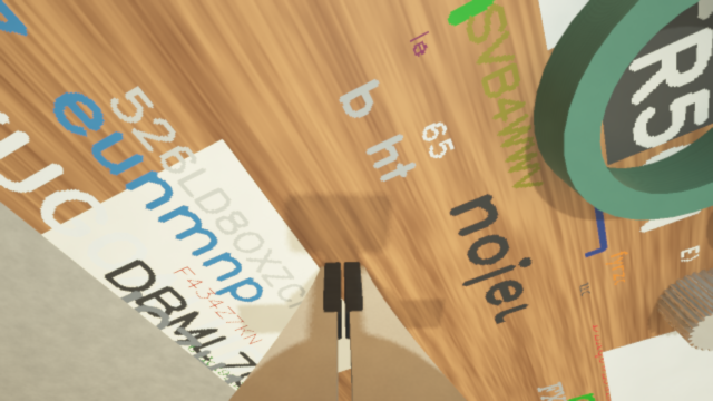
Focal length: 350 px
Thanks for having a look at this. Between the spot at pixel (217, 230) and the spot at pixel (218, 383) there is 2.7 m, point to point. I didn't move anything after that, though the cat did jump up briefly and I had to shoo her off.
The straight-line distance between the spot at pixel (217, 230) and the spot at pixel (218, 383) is 2.7 m.
